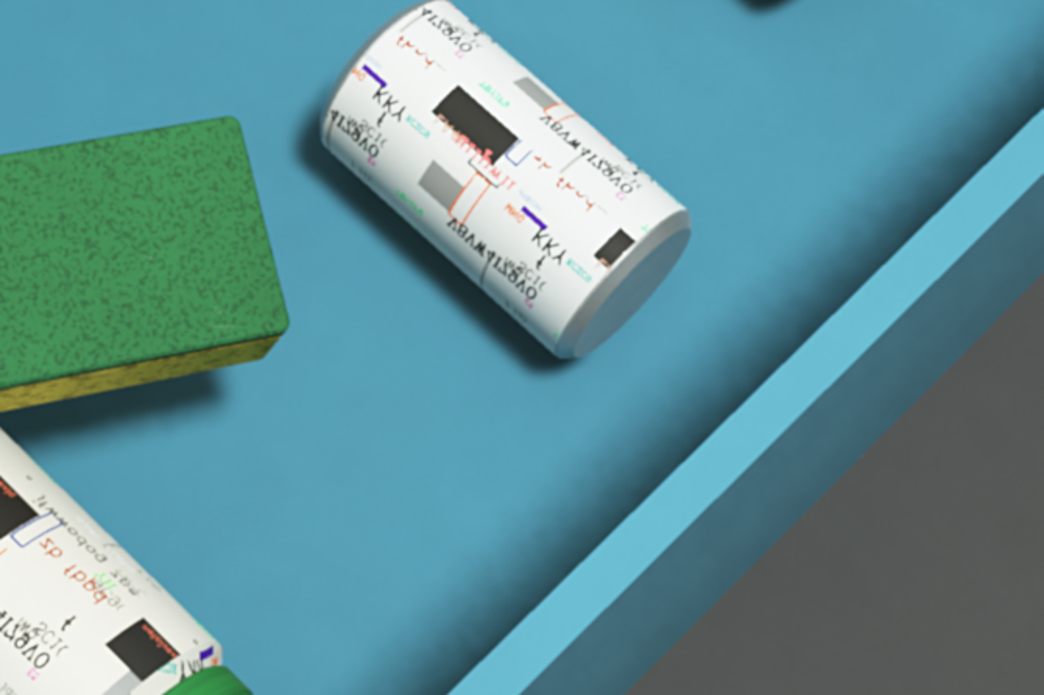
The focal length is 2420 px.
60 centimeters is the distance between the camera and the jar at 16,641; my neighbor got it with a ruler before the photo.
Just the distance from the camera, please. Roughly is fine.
60 centimeters
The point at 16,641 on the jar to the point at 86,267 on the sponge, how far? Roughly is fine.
around 10 centimeters
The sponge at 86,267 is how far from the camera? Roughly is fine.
around 61 centimeters
